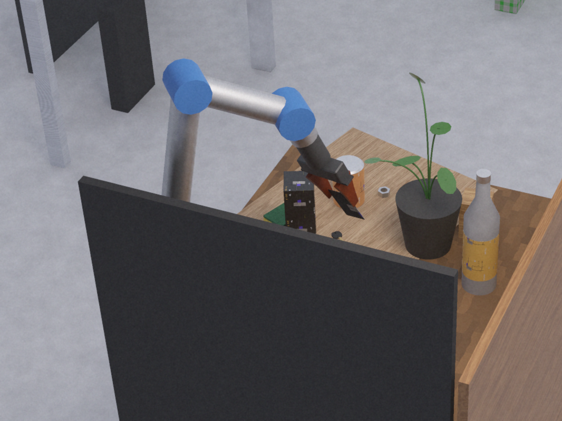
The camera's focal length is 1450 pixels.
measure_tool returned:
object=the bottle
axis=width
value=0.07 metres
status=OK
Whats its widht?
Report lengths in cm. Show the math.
True size = 7.0 cm (from the question)
No estimate is needed, so the answer is 7.0 cm.
